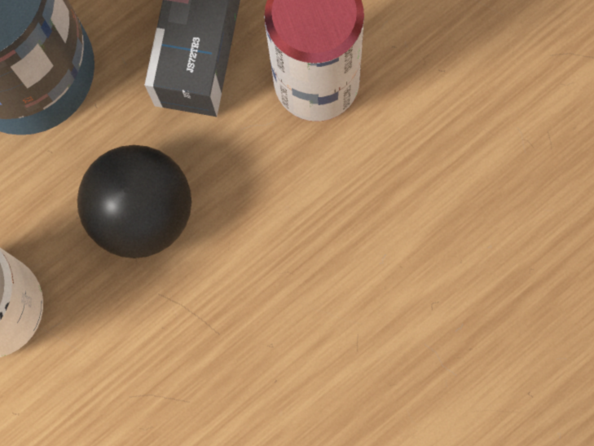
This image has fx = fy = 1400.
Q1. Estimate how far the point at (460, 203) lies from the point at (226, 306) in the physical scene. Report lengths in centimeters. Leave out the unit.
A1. 15.6

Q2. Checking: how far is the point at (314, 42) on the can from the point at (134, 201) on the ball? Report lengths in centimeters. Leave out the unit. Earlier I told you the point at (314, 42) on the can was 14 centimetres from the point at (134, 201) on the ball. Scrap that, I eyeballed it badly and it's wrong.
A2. 14.3

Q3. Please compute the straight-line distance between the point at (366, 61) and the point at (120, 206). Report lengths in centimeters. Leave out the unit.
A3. 18.7

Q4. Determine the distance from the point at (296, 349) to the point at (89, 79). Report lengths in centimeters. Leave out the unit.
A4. 20.9

